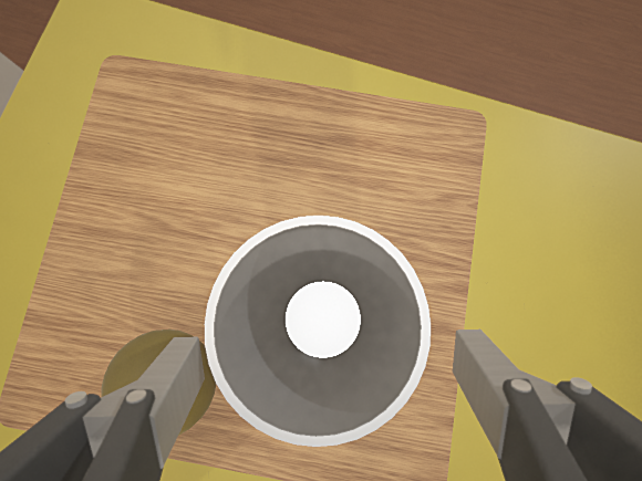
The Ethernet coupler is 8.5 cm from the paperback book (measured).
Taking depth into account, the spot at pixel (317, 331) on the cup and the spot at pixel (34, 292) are 18 cm apart.
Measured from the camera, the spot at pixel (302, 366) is 20 cm away.
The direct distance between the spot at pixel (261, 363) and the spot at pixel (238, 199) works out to 13 cm.
